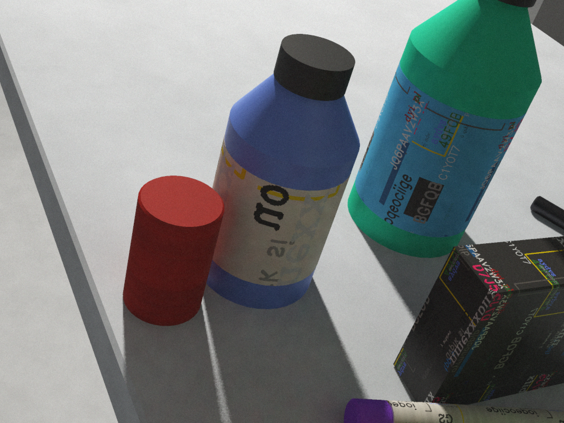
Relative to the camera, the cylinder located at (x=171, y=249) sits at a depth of 27.3cm.
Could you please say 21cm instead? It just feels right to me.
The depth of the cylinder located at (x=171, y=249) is 27.3cm.
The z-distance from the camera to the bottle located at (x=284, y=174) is 27.7cm.
